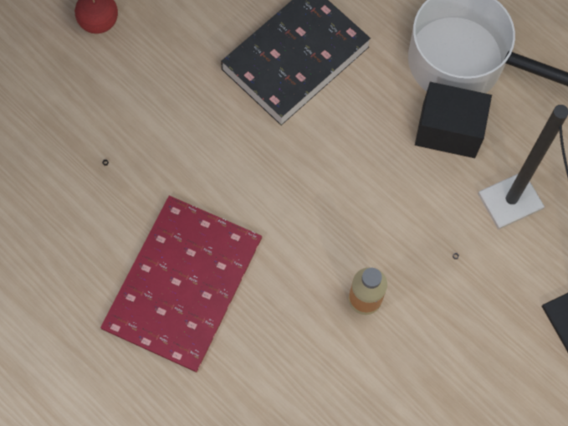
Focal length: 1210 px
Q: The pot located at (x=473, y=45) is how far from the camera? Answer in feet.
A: About 7 feet
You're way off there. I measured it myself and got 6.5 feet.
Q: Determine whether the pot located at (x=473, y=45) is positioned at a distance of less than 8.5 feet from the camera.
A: Yes
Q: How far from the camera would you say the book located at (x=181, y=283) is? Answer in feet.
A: About 6 feet
